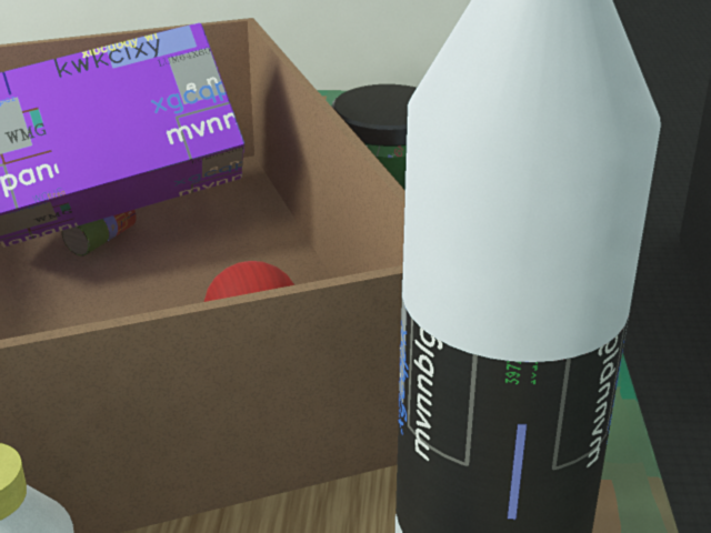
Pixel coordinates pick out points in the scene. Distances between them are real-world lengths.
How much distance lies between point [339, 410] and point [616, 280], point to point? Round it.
~0.19 m

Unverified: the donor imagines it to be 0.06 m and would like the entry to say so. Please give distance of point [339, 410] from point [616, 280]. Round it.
~0.19 m

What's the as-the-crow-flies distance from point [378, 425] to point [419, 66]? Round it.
~0.54 m

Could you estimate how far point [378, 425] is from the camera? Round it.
~0.53 m

